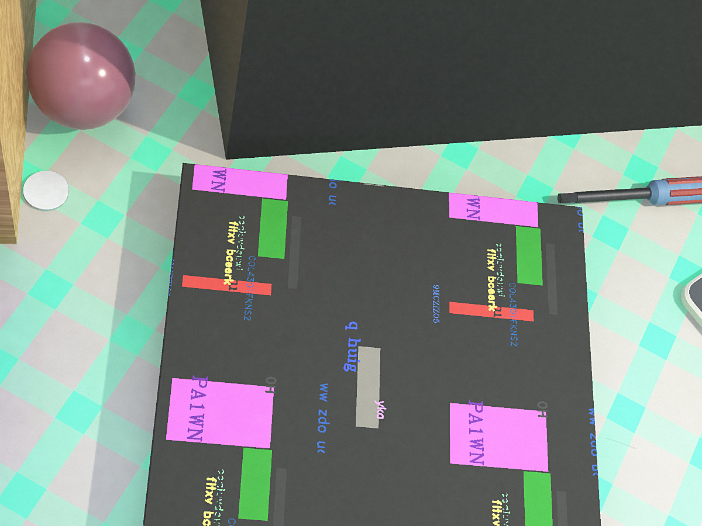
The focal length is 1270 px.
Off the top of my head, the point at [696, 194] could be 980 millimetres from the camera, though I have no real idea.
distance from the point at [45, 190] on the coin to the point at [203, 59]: 124 millimetres
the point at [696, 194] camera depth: 724 millimetres
